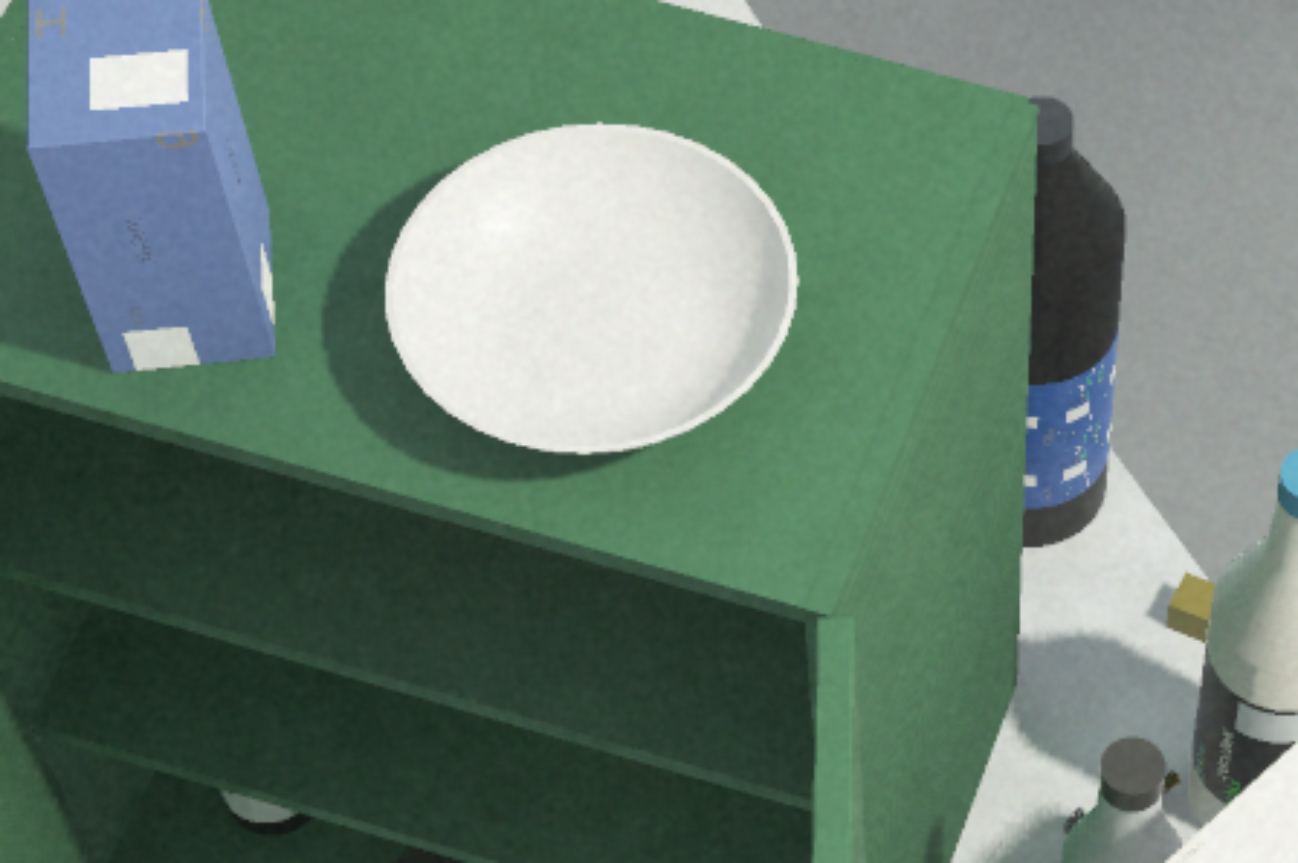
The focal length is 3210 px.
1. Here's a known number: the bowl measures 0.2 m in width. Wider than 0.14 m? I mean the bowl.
yes
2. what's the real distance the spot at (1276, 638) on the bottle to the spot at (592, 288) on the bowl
0.51 m
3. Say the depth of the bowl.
1.62 m
